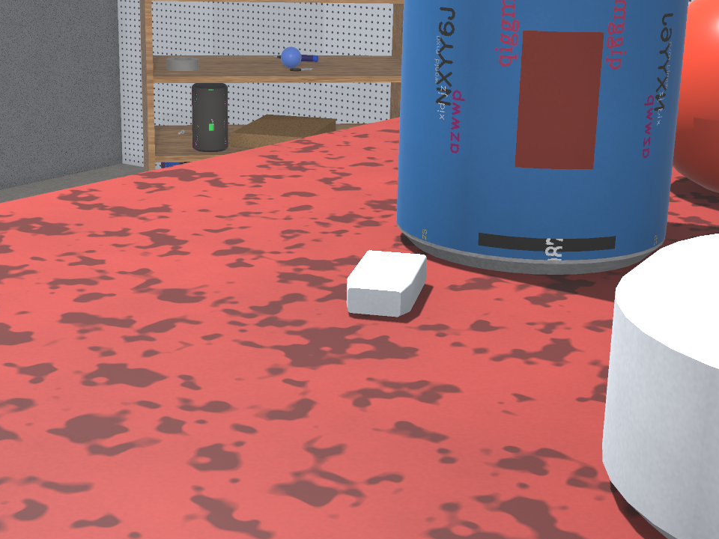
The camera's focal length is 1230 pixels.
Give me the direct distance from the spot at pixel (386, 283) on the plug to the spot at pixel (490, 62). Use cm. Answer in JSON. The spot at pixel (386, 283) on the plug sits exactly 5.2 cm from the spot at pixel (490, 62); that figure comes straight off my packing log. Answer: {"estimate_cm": 5.2}
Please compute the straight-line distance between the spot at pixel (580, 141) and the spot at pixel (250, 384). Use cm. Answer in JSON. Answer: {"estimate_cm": 9.3}
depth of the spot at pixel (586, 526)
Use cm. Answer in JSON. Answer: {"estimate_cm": 15.4}
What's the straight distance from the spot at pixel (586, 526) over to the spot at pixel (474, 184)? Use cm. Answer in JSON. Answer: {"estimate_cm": 11.3}
